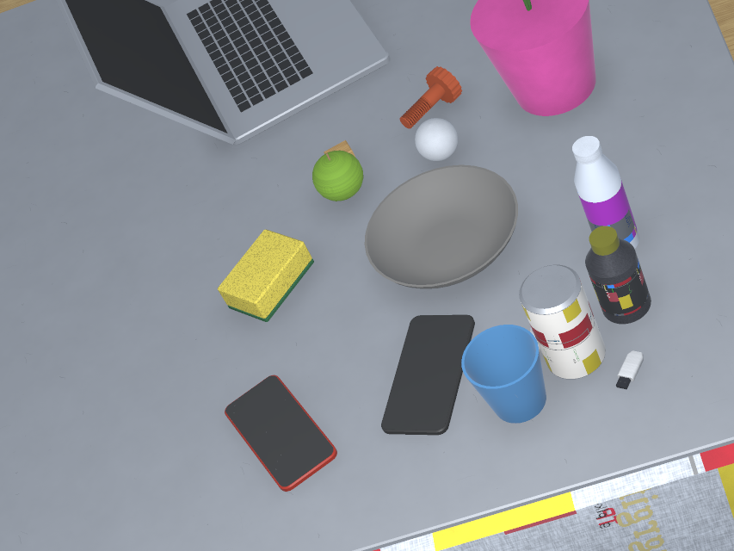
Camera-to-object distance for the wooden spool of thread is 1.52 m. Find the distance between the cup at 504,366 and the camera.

1.83 m.

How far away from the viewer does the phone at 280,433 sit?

1.9 m.

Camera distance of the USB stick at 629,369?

1.8 m.

